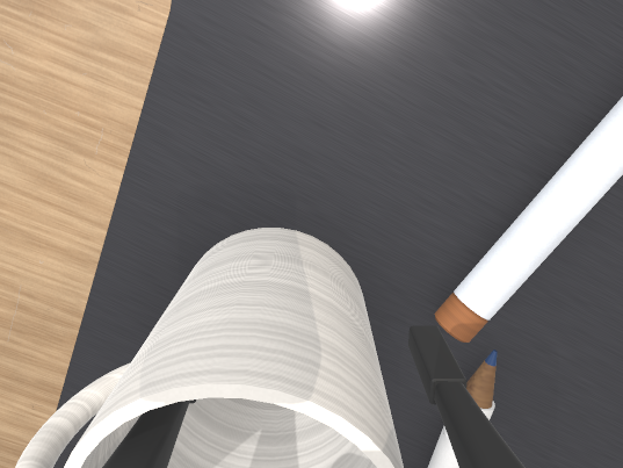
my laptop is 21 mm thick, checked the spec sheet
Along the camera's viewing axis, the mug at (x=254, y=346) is 97 mm out.
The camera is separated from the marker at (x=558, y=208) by 159 mm.
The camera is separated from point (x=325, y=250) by 172 mm.
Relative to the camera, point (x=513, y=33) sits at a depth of 156 mm.
